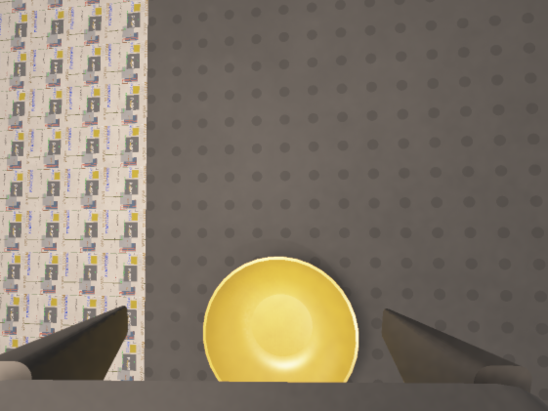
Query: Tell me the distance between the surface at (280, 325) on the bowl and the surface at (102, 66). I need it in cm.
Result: about 129.1 centimeters
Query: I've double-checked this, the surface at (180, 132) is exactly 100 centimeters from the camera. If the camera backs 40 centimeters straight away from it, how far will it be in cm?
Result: 140 centimeters
